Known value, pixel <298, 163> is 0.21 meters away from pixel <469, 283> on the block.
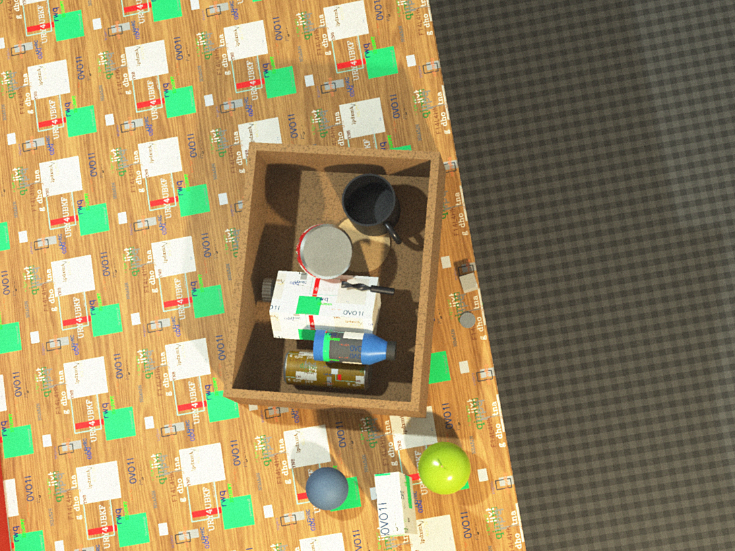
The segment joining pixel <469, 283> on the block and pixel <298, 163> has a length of 0.21 meters.
